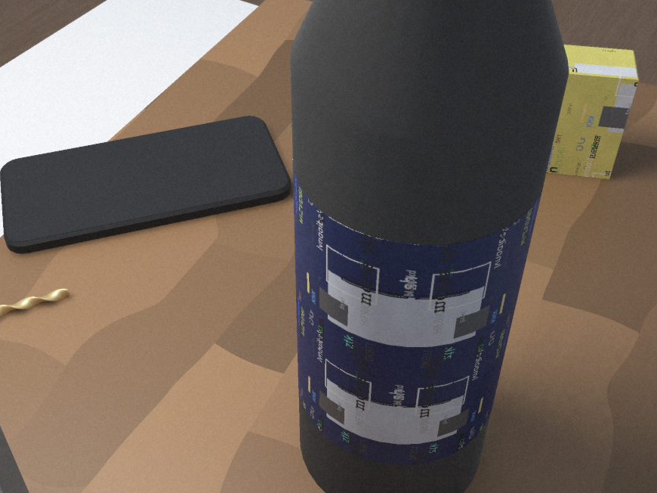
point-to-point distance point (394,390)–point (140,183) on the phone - 24 cm.
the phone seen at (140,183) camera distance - 47 cm.
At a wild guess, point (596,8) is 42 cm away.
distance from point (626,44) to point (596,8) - 17 cm.
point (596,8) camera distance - 212 cm.
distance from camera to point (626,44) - 200 cm.
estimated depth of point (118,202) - 46 cm.
